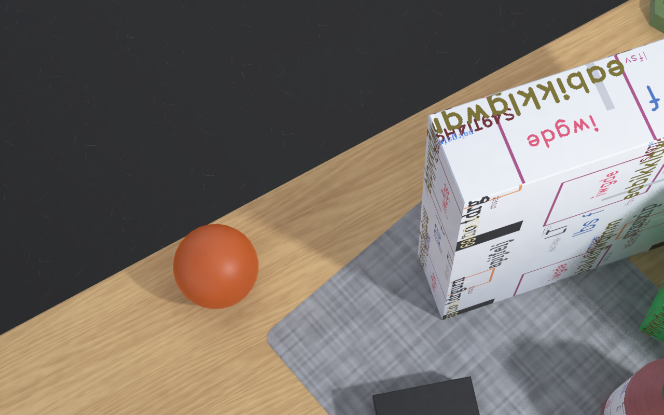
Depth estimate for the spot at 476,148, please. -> ~22.7 inches.
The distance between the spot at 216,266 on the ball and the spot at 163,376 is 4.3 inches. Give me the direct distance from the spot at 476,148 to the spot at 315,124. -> ~47.1 inches.
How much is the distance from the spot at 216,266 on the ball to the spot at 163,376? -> 4.3 inches.
